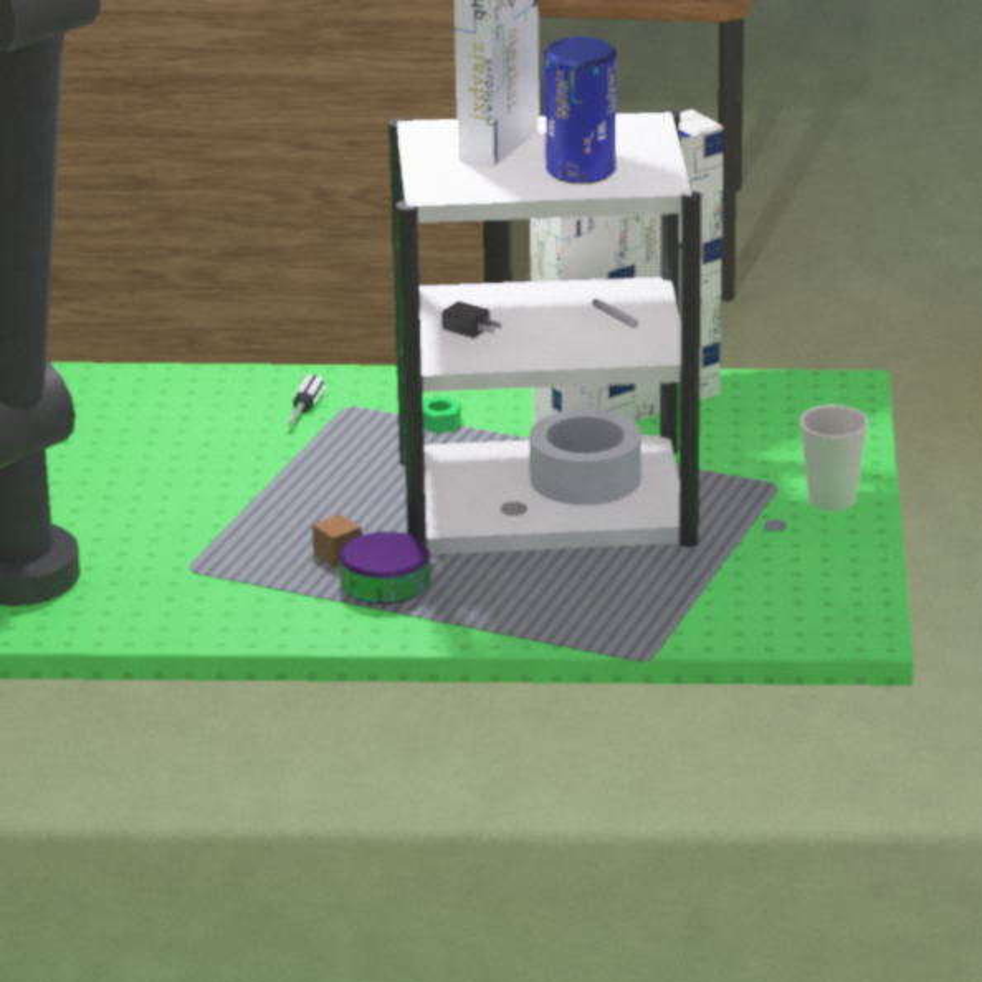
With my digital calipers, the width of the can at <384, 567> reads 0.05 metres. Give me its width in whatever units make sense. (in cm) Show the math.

Real size ≈ 5.0 cm (from the question)
Answer: 5.0 cm
